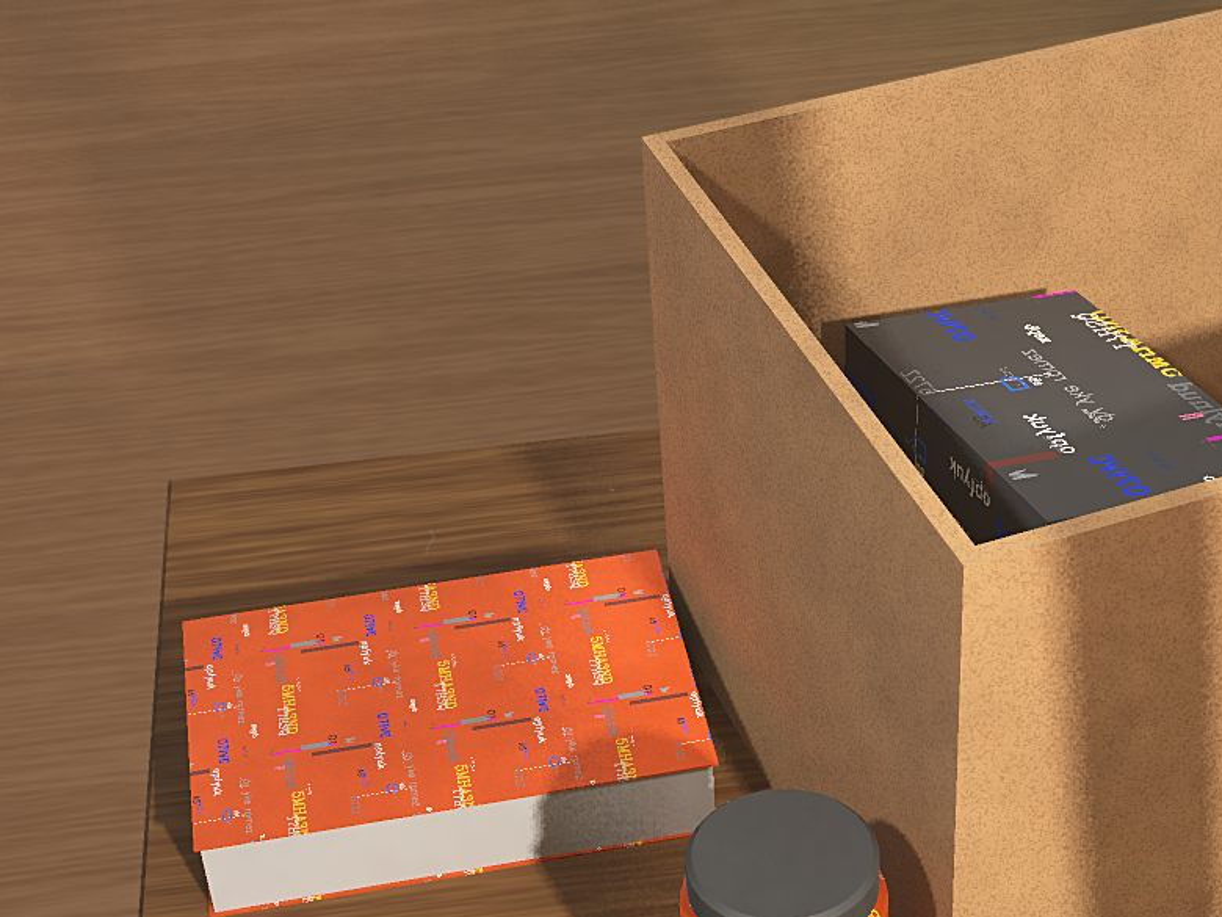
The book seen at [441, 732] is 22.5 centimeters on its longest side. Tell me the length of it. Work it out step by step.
True size: about 22.5 cm (given)
No estimate is needed, so the answer is 22.5 cm.
